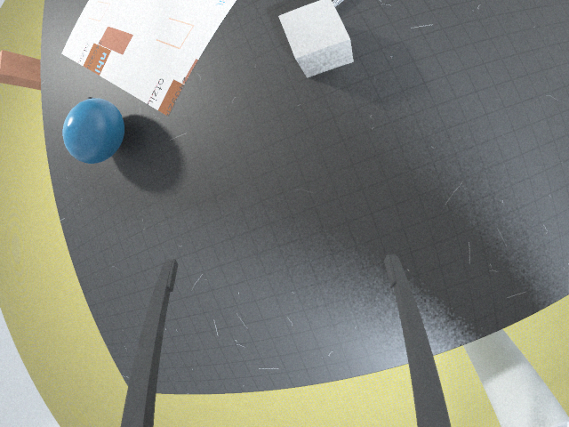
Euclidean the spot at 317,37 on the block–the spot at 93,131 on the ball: 22.1cm
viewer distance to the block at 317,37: 18.2cm
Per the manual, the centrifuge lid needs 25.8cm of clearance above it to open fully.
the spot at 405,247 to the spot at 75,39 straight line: 53cm
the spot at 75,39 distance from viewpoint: 31.1cm
